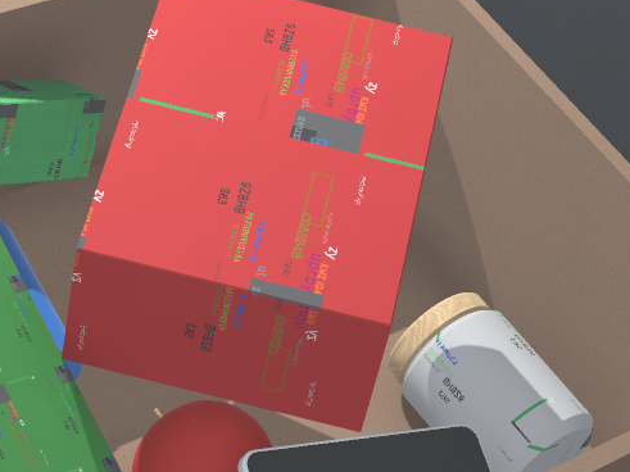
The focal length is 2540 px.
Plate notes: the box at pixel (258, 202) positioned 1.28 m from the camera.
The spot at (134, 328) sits 1.28 m from the camera.
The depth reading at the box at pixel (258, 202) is 1.28 m.
